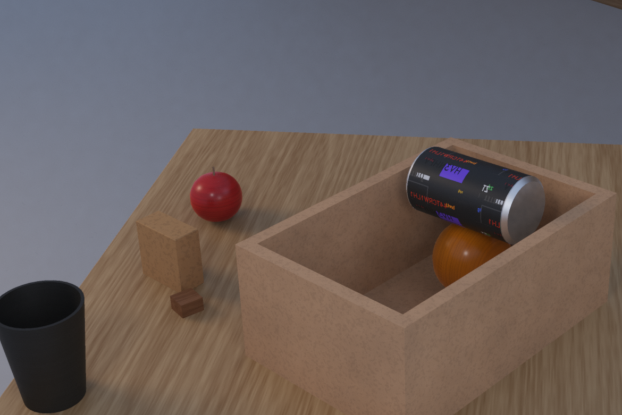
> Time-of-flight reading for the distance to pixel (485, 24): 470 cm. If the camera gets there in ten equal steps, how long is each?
47 cm
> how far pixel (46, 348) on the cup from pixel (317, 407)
29 cm
